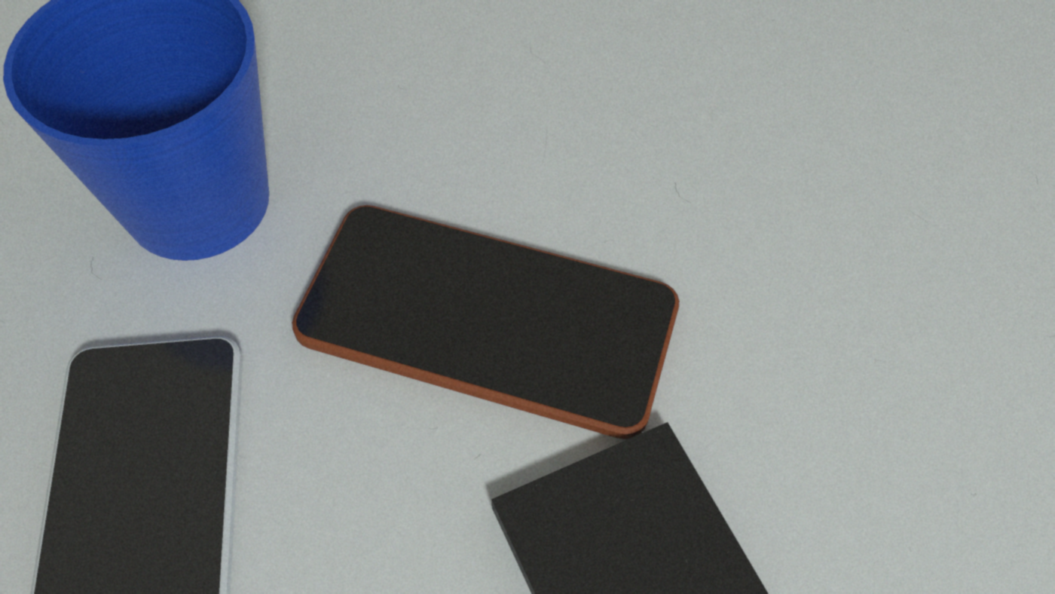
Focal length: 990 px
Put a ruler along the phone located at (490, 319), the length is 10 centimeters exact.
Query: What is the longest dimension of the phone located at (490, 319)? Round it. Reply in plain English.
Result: The span of the phone located at (490, 319) along its longest direction is 10 centimeters.
